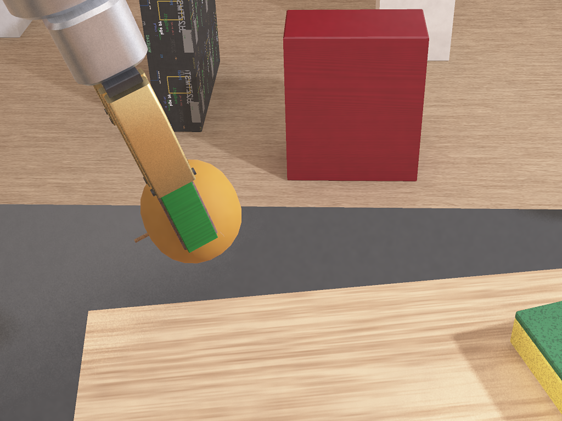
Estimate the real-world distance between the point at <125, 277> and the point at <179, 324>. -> Approximately 8.1 centimeters
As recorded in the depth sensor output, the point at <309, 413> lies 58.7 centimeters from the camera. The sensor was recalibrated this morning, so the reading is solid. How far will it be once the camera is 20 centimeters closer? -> 38.7 centimeters
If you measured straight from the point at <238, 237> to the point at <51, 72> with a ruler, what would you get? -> Approximately 237.2 centimeters
